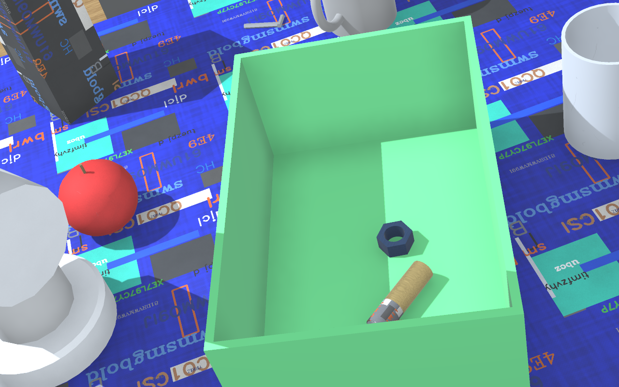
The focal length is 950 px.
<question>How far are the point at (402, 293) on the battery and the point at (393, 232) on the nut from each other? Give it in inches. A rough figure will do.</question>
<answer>3</answer>
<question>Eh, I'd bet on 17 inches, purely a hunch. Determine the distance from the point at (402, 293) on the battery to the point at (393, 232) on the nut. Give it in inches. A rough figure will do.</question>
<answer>3</answer>
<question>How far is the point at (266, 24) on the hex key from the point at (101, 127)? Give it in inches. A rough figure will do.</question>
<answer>8</answer>
